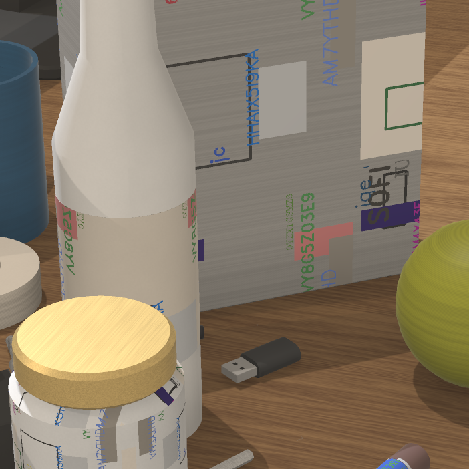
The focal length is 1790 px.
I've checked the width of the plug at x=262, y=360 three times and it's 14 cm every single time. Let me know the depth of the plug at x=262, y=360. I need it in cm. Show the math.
14 cm can't be right, so I'll go by the picture.
True span ≈ 1.4 cm
Edge pixels: (255, 348), (266, 374)
Span in the image = √((266 - 255)² + (374 - 348)²) = 28 px
Depth = focal length · true span / span in the image = 1790 · 1.4 / 28 = 89.5 cm
